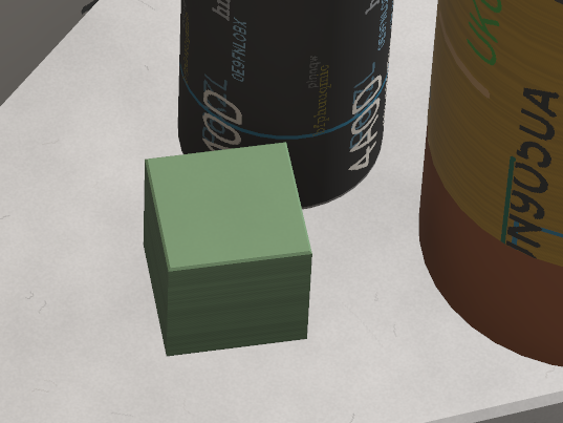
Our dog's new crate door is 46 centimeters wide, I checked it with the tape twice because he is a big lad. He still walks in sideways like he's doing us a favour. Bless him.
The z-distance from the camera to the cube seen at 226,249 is 116.6 centimeters.
